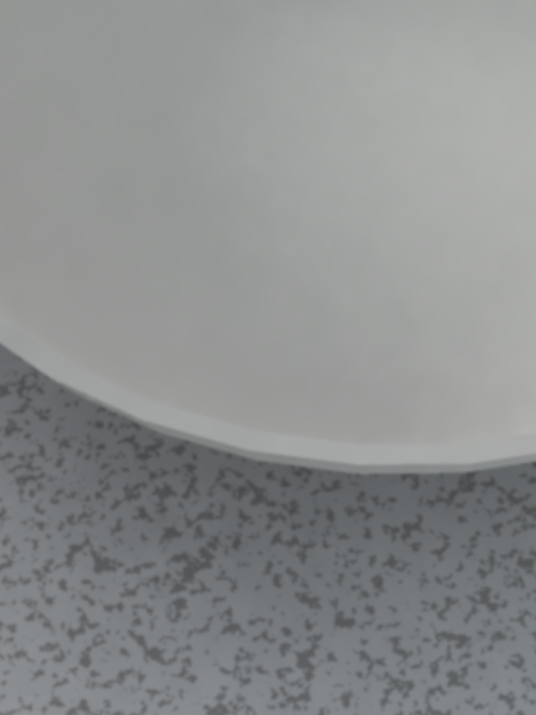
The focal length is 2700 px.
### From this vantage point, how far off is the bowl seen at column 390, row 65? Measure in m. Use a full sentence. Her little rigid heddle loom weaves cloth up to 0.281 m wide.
The distance between the lens and the bowl seen at column 390, row 65 is 0.412 m.

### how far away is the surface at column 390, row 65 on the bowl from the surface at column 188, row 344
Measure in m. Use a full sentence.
The direct distance between the surface at column 390, row 65 on the bowl and the surface at column 188, row 344 works out to 0.063 m.

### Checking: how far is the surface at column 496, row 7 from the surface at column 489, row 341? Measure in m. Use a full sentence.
As the crow flies, the surface at column 496, row 7 to the surface at column 489, row 341 is 0.066 m.

